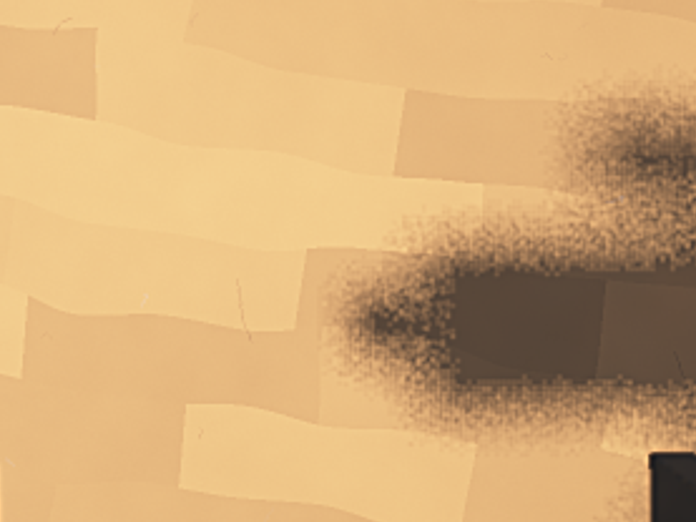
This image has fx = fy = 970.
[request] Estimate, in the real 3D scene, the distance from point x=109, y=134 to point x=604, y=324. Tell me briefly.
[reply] About 18.4 centimetres.
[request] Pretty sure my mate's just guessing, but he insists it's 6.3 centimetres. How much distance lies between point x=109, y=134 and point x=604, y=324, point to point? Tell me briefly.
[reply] Approximately 18.4 centimetres.
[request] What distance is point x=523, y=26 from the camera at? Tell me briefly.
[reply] Approximately 34 centimetres.
